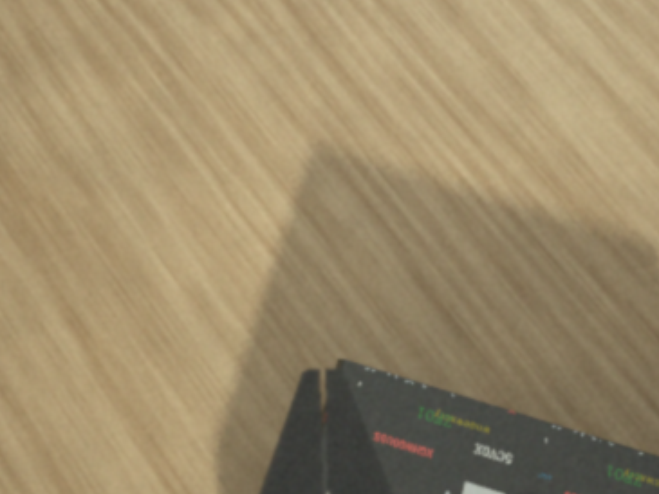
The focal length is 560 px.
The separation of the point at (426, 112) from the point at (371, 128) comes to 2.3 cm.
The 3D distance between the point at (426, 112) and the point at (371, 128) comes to 2.3 cm.
